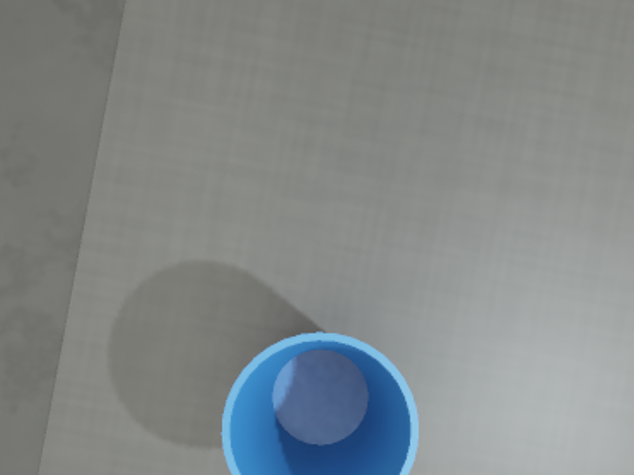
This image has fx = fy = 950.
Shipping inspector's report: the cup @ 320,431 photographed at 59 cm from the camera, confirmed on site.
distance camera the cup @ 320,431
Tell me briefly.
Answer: The camera depth at the cup @ 320,431 is 59 cm.
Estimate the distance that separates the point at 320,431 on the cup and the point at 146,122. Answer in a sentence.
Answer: The vector from the point at 320,431 on the cup to the point at 146,122 has a length of 22.2 cm.
